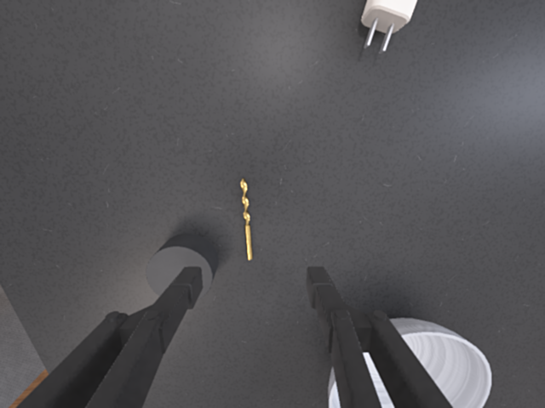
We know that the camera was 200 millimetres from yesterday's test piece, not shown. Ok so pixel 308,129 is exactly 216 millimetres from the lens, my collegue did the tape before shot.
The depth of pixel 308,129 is 216 millimetres.
